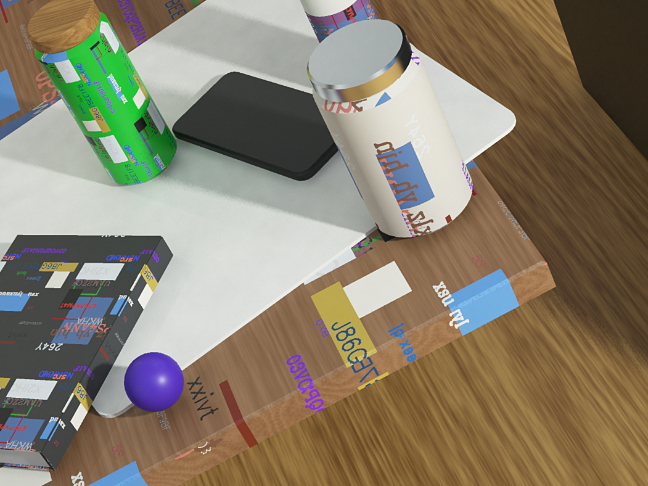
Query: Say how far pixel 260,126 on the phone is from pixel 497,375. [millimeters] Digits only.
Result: 817
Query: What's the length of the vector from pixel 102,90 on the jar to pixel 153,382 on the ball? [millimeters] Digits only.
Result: 262
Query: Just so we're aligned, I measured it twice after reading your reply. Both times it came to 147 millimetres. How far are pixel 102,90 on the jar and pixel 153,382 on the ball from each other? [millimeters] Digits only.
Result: 147
